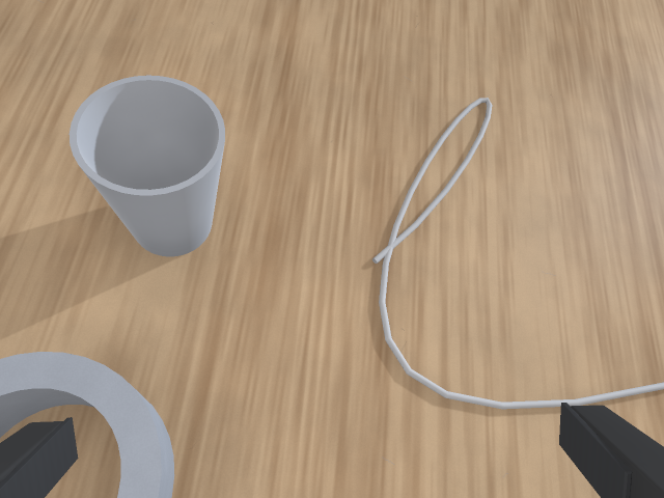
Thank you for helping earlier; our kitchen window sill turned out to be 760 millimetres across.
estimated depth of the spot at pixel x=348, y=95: 377 millimetres
